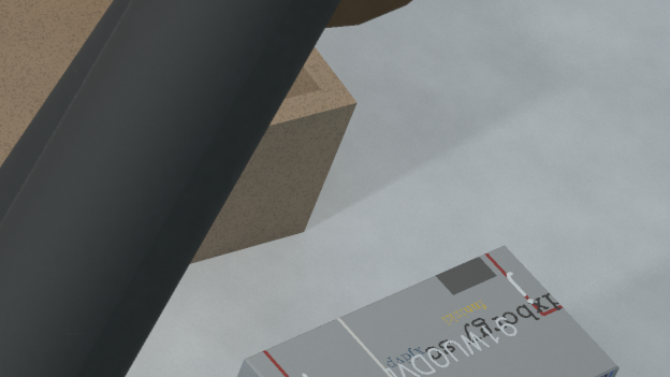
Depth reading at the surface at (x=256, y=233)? 62.4 inches
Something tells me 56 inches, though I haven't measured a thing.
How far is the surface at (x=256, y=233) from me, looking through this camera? 62.4 inches
